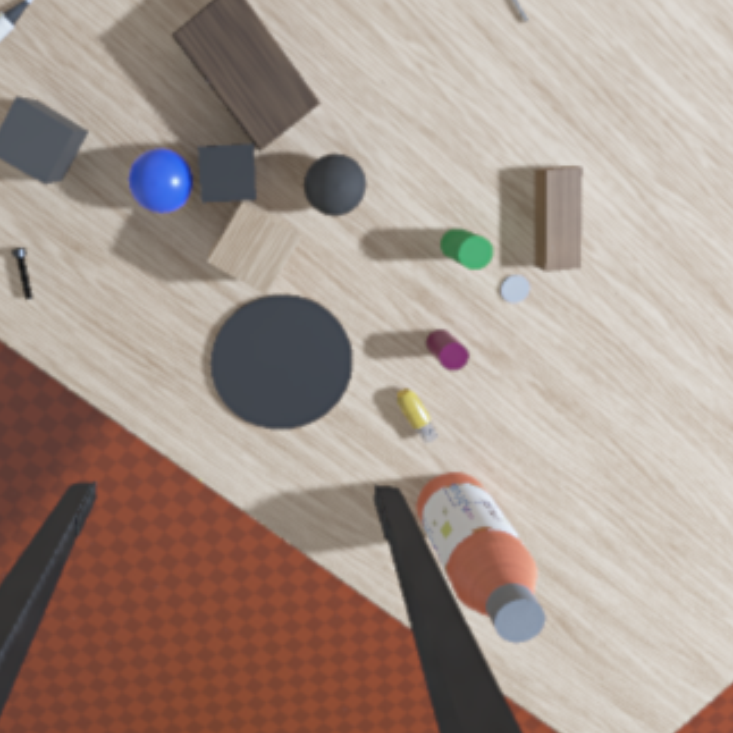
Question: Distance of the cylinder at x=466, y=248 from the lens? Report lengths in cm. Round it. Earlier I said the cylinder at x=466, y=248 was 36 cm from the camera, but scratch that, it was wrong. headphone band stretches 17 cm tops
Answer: About 39 cm

